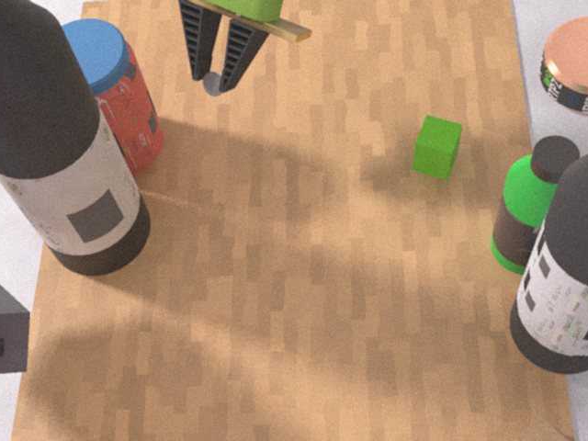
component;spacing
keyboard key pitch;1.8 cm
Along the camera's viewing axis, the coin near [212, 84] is 66.2 cm out.
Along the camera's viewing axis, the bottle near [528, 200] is 59.1 cm out.
